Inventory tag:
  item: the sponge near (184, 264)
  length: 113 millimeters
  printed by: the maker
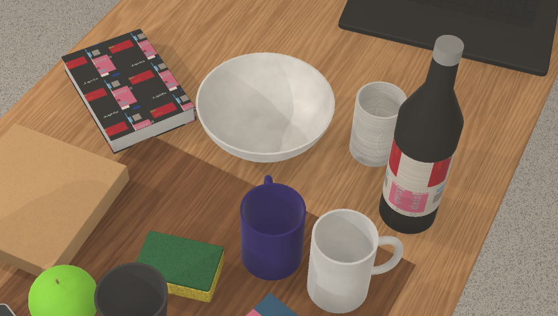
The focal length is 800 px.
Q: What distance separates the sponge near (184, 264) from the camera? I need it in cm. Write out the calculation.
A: Actual span = 11.3 cm, as given
Endpoints: (138, 256), (219, 275)
Span in pixels = sqrt((219 - 138)**2 + (275 - 256)**2) = 83 px
Depth = focal length * actual span / span in pixels = 800 * 11.3 / 83 = 108.9 cm
